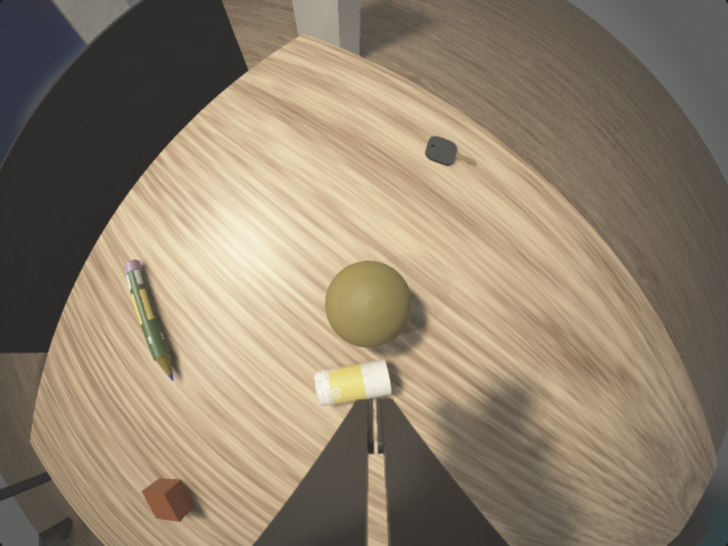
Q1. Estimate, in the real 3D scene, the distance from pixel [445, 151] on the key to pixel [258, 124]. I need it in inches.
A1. 7.1

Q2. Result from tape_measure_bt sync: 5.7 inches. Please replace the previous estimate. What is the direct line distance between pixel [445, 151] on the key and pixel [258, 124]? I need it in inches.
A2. 5.7

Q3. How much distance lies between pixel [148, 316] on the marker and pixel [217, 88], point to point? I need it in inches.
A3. 15

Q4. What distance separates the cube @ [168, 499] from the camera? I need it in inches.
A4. 4.7

